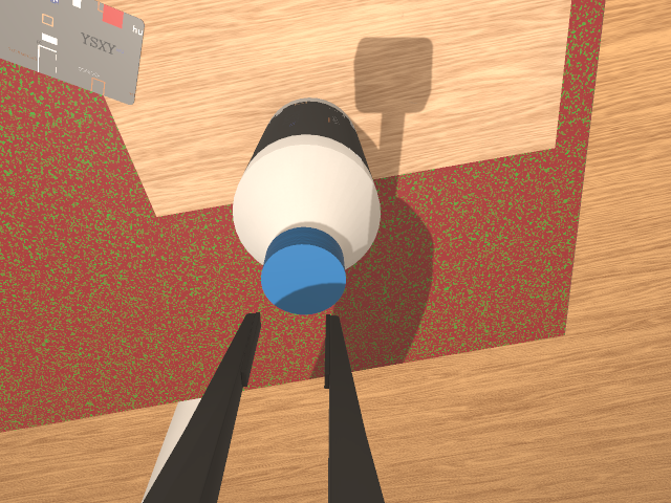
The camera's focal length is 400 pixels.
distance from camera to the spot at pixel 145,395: 415 millimeters
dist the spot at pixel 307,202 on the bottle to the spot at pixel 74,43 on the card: 212 millimeters
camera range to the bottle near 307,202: 154 millimeters
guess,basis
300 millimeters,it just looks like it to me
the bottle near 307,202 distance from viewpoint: 154 millimeters
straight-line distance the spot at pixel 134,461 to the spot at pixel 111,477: 160 millimeters
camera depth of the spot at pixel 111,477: 1676 millimeters
